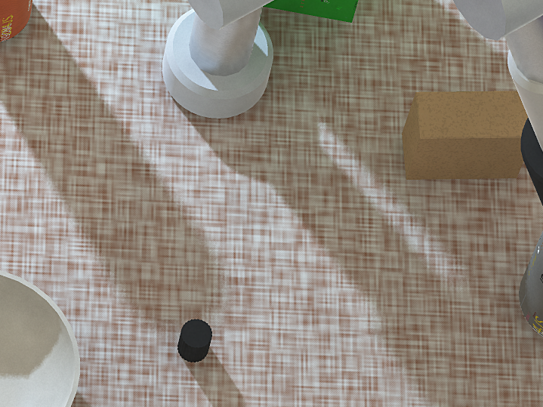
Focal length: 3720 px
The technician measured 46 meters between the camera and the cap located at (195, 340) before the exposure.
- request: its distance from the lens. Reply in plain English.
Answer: That 46 meters doesn't fit this picture. I'd estimate 2.29 meters.
